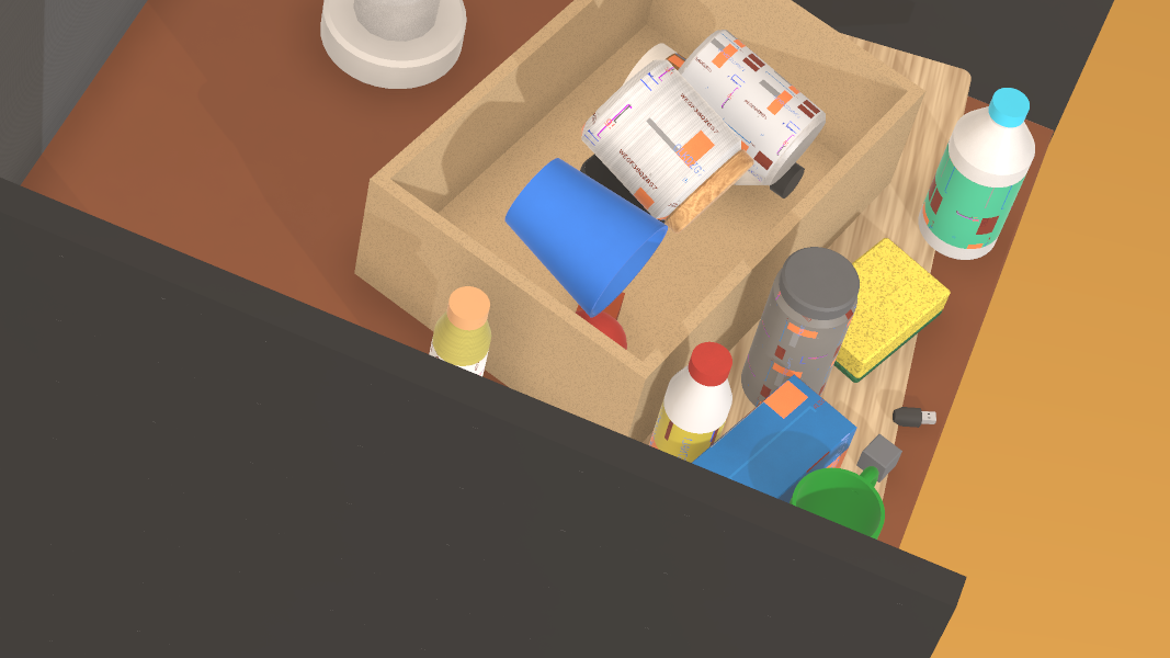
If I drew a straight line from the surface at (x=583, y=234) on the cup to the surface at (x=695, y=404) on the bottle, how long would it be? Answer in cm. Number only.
16
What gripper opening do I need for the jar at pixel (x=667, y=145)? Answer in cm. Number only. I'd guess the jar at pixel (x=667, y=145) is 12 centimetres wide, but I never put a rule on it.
11
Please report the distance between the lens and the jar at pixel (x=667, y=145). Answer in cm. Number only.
216
